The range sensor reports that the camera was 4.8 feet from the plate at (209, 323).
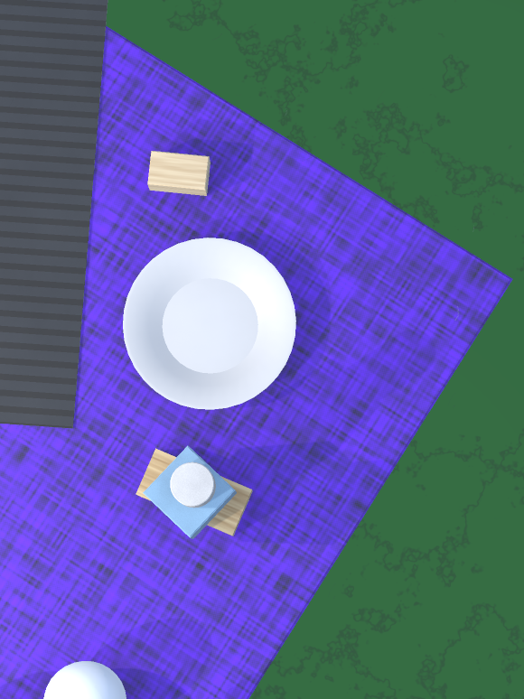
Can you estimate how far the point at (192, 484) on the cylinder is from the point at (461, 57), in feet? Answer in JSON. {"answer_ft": 3.2}
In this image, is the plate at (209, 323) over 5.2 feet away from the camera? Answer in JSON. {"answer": false}
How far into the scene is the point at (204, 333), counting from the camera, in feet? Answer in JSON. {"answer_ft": 4.8}
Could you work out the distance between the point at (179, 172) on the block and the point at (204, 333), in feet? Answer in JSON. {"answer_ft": 0.4}
